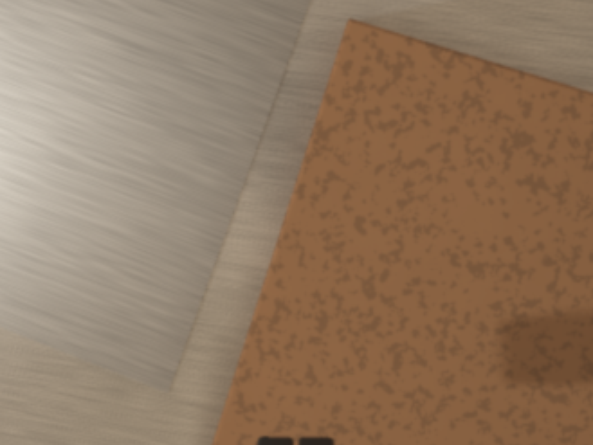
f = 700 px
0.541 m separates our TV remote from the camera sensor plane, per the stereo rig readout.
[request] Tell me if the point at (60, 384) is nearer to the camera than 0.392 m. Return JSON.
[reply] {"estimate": true}
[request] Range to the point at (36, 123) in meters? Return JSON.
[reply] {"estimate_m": 0.255}
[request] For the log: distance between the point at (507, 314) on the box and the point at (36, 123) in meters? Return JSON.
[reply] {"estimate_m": 0.176}
